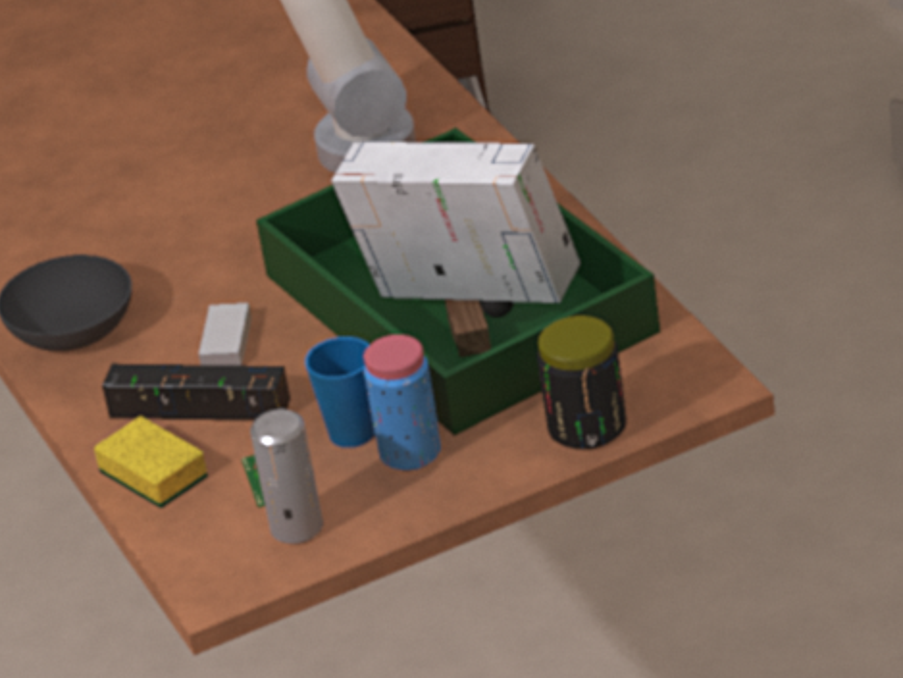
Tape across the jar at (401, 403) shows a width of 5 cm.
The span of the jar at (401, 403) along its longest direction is 11 cm.
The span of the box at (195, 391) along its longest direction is 15 cm.
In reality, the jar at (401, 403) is 5 cm wide.
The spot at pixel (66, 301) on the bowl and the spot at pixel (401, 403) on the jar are 42 cm apart.
